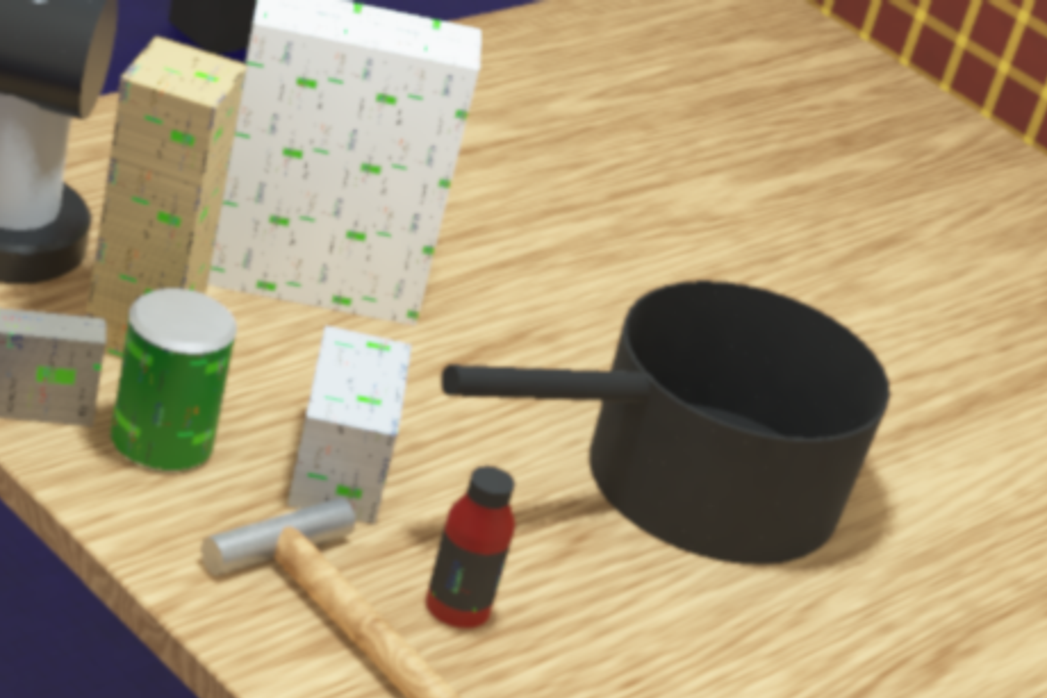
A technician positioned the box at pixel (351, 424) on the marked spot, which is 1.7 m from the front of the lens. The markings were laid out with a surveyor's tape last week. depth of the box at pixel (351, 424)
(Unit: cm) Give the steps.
Depth: about 170.0 cm (from the question)
No estimate is needed, so the answer is 170.0 cm.
